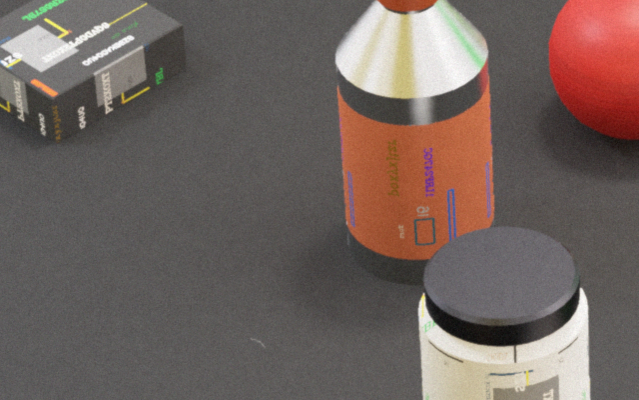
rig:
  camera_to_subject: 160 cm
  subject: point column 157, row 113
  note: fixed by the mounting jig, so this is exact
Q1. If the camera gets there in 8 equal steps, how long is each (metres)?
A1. 0.2

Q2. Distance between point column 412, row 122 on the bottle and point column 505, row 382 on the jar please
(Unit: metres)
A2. 0.14

